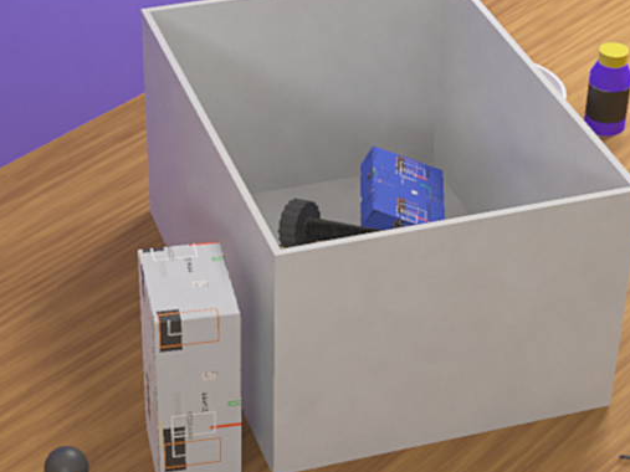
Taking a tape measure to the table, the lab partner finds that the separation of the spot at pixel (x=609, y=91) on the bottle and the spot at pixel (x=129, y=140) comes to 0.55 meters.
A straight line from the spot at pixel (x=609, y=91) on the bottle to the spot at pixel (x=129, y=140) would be 0.55 meters long.
